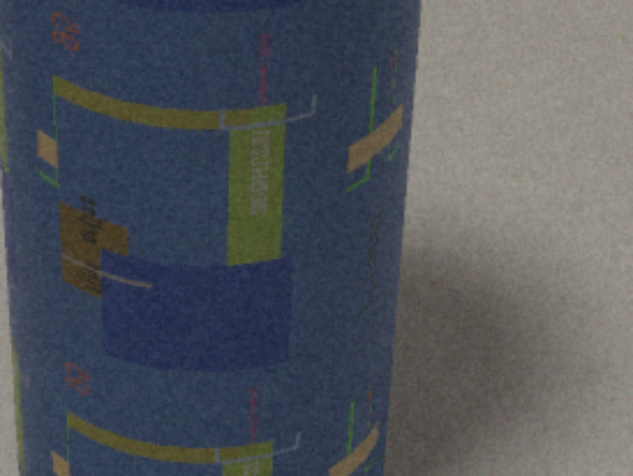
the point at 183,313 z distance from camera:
0.296 m
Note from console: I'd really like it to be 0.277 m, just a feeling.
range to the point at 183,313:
0.296 m
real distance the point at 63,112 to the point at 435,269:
0.119 m
